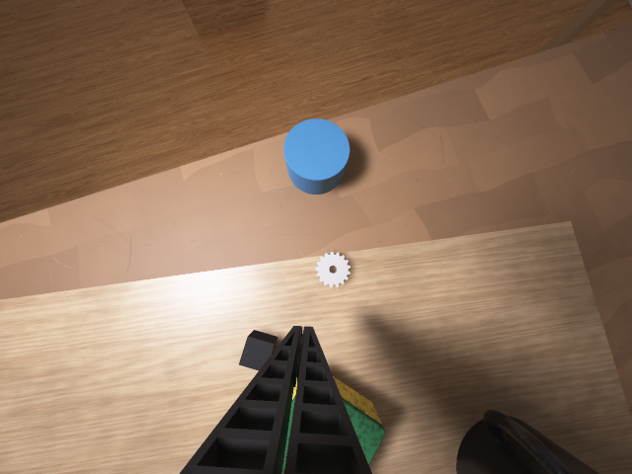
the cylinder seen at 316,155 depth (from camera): 8.3in.
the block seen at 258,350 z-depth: 7.8in.
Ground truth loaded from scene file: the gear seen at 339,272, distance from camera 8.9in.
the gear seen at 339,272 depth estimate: 8.9in.
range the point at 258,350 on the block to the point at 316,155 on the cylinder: 6.9in.
